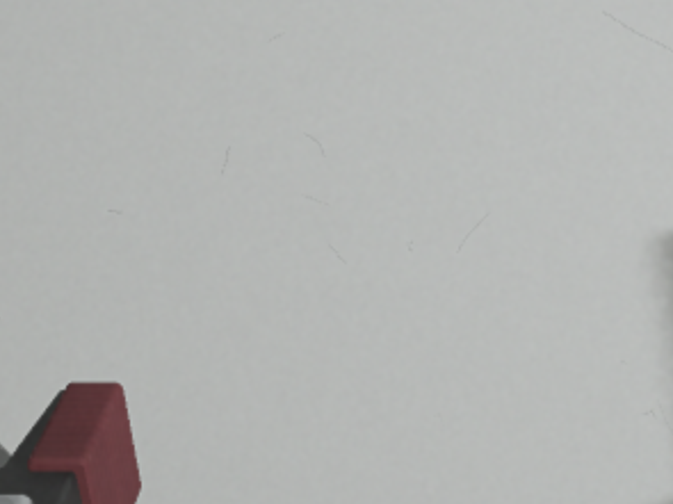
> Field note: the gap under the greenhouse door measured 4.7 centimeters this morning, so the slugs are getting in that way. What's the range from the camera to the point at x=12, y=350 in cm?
34.8 centimeters
